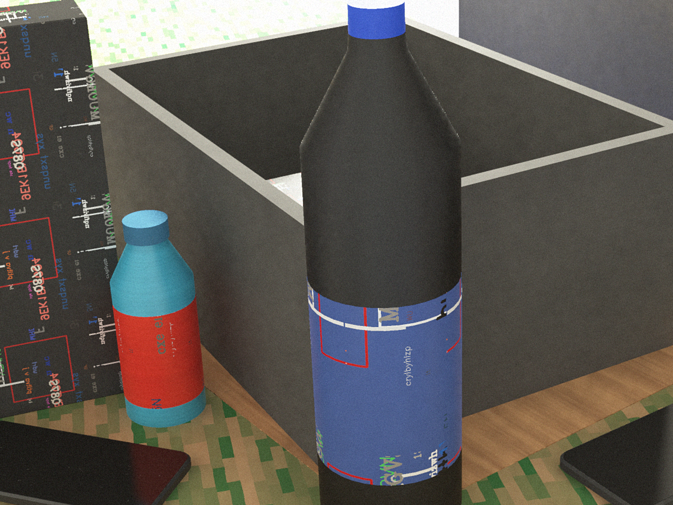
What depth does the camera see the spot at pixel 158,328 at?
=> 84.4 cm
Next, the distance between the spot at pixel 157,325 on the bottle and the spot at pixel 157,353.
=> 2.1 cm
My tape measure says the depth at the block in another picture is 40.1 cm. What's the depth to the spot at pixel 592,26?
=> 183 cm
